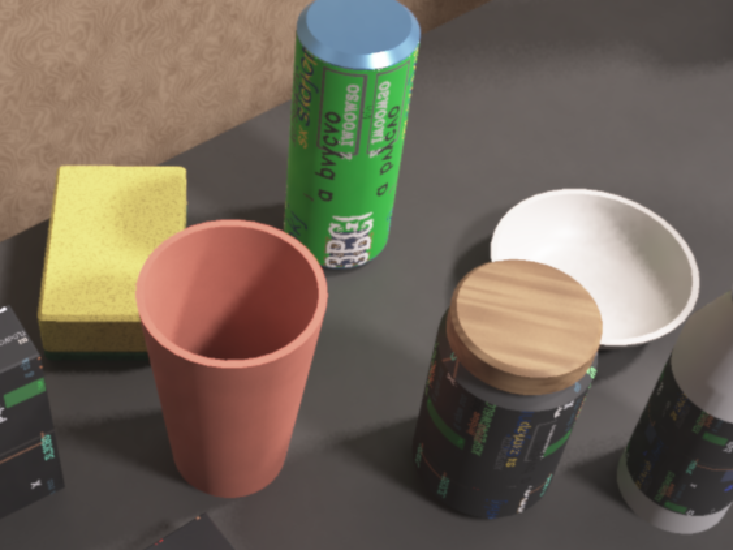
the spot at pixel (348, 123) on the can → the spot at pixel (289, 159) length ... 5cm
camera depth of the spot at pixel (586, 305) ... 46cm
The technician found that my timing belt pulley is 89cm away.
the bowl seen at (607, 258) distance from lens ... 61cm
